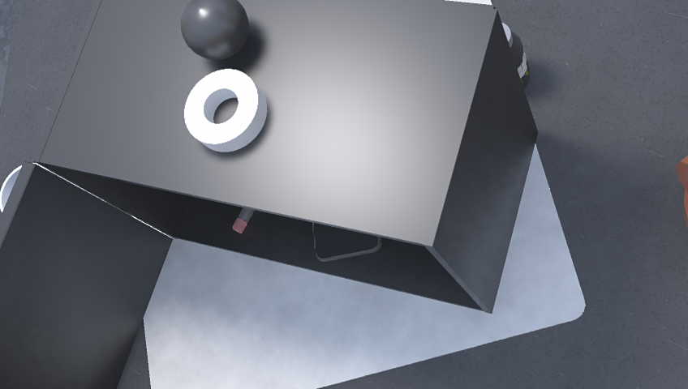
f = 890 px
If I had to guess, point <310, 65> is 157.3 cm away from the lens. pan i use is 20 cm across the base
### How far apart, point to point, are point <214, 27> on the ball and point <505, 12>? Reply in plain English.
The distance is about 39.3 cm.

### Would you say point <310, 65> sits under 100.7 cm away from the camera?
Yes.

